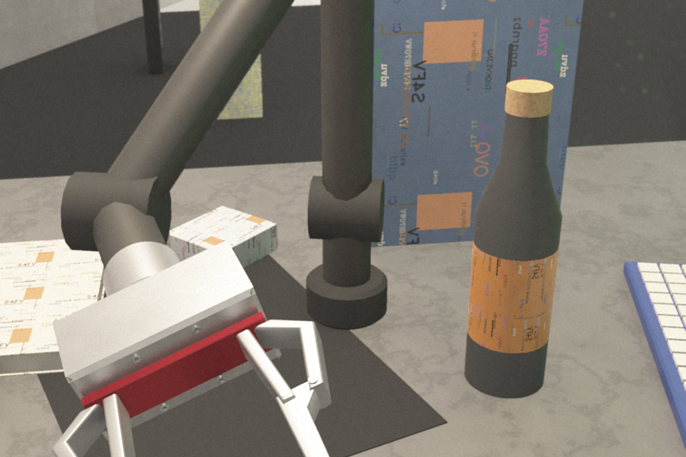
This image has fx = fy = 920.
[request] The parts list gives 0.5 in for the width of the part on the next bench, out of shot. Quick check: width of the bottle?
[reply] about 2.3 in
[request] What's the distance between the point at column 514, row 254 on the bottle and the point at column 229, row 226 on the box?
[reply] about 13.5 in
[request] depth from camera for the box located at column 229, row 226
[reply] about 35.6 in
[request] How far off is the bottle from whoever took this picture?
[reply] about 25 in
